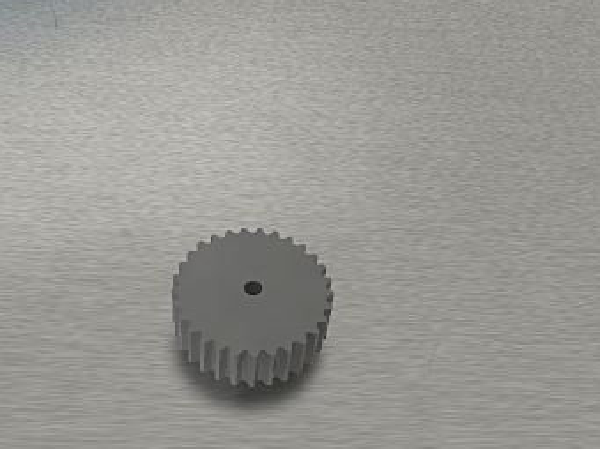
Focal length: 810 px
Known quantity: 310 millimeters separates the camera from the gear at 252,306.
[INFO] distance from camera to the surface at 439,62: 462 millimeters
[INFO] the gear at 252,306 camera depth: 310 millimeters
